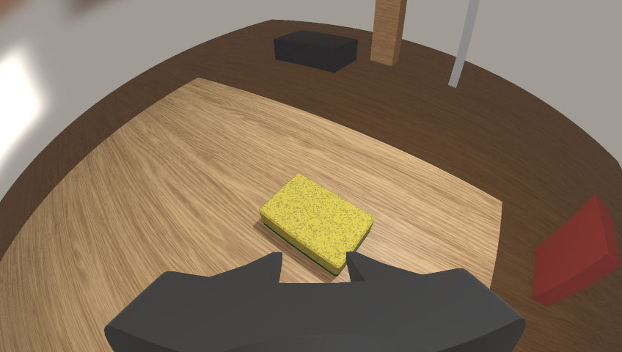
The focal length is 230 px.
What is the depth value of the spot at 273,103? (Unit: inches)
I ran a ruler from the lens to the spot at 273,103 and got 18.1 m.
That 18.1 m doesn't fit this picture. I'd estimate 18.1 in.
